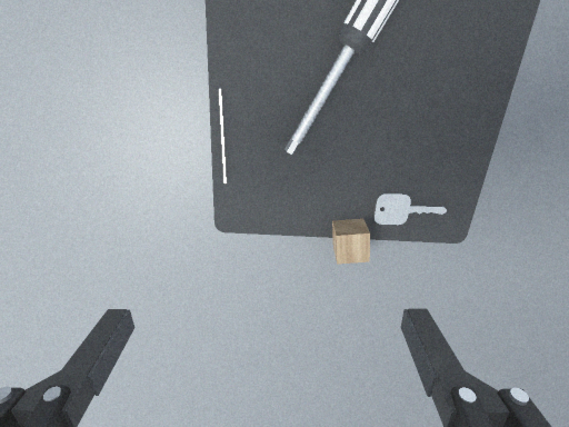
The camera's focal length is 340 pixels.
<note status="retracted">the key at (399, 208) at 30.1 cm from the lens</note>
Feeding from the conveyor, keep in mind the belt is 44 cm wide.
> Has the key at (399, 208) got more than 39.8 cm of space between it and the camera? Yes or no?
no
